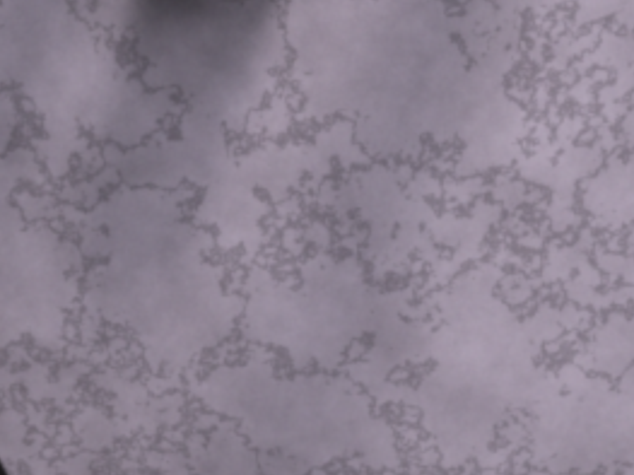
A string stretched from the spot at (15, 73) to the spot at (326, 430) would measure 29.1 cm.
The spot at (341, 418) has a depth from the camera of 54.1 cm.
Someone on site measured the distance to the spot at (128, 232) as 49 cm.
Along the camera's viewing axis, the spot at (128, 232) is 49 cm out.
